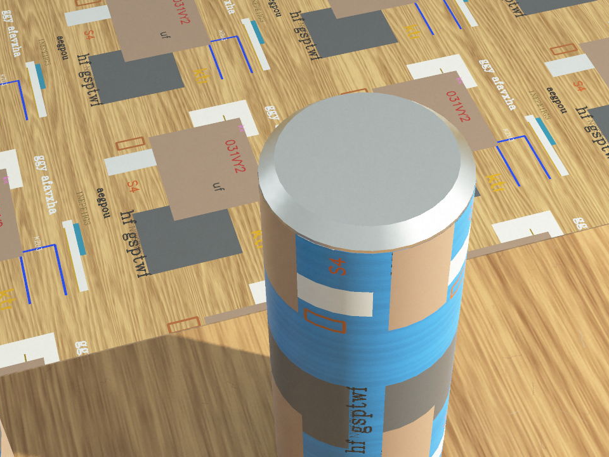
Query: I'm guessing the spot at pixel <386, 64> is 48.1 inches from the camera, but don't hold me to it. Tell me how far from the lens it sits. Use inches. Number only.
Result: 61.3
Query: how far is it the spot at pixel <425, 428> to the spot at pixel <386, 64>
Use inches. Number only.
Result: 48.7
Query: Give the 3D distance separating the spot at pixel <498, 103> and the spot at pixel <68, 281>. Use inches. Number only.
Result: 22.1
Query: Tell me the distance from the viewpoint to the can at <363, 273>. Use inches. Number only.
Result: 11.4
